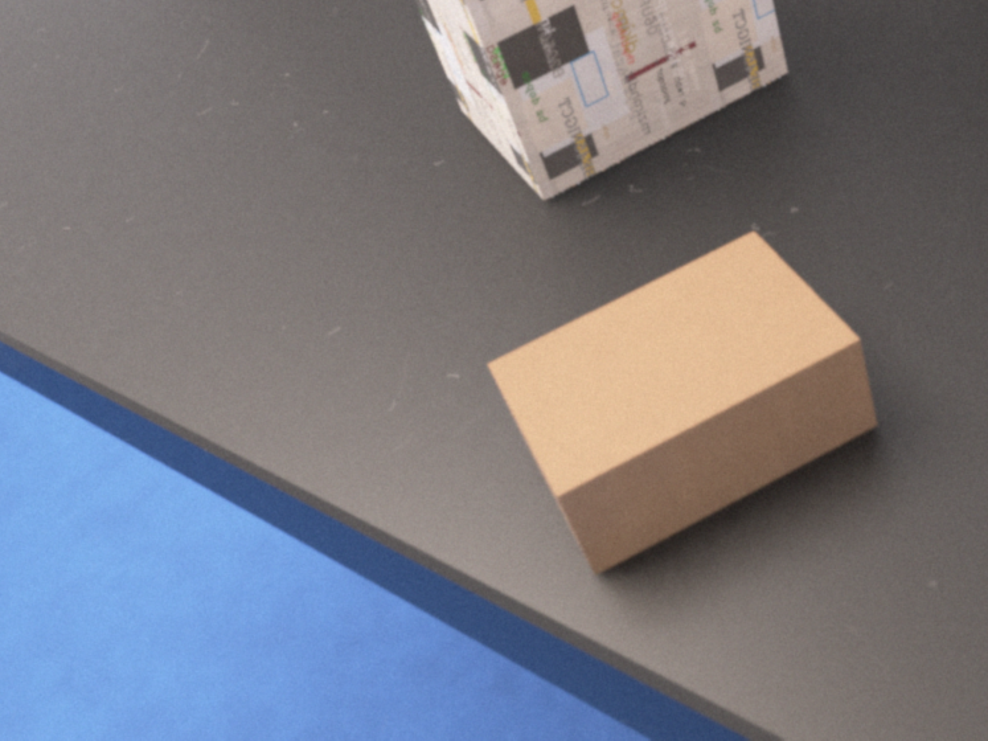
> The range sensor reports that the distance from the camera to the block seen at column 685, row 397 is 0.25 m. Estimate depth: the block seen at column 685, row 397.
From what you told me, 0.25 m.
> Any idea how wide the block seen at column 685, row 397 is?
0.071 m
